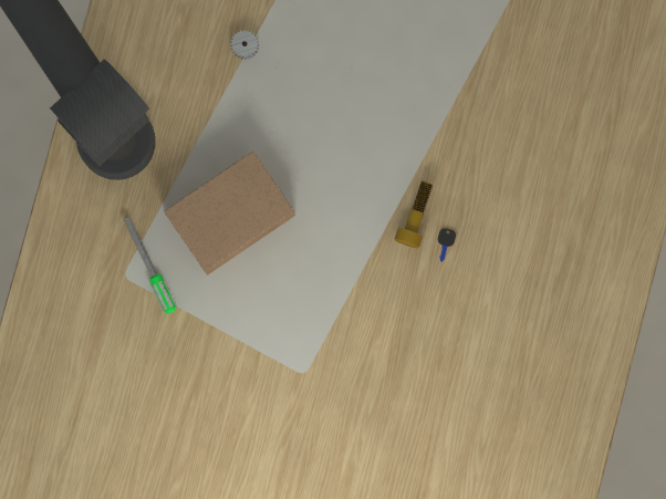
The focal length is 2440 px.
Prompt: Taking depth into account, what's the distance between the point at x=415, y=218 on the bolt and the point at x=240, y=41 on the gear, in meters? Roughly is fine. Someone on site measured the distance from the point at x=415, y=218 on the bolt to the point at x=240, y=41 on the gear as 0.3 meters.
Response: 0.3 meters

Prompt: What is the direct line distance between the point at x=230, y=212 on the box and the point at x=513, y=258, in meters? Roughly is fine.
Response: About 0.3 meters

